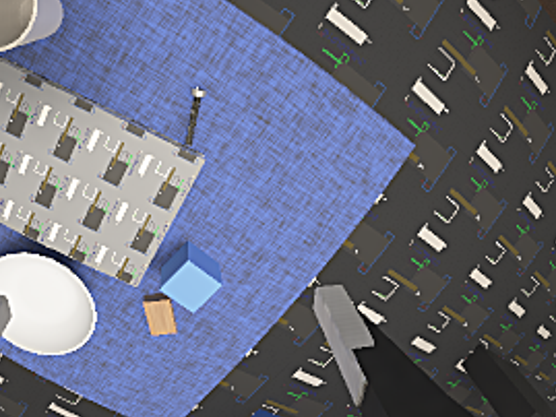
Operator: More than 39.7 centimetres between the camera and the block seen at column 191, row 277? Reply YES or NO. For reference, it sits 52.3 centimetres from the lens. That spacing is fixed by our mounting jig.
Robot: YES
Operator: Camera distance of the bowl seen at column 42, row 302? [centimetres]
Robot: 55.2
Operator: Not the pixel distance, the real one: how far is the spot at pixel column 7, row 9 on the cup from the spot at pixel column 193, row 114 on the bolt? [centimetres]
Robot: 25.5
